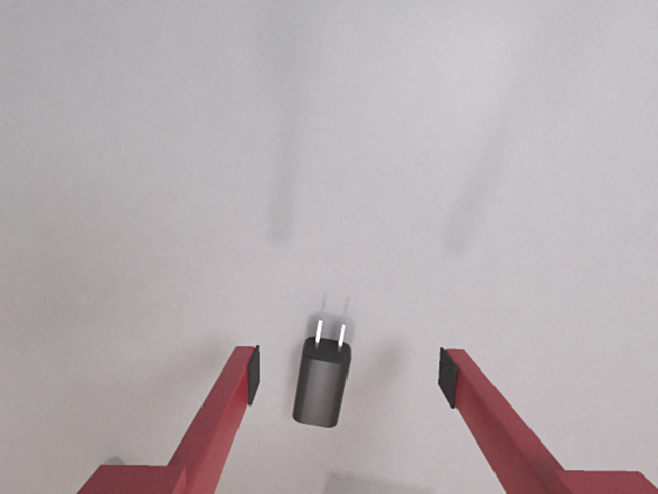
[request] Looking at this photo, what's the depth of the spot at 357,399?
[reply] approx. 23.7 cm
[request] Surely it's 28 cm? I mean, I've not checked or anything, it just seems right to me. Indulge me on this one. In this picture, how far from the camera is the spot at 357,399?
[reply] approx. 23.7 cm
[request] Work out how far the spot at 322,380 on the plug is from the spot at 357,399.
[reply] approx. 4.2 cm
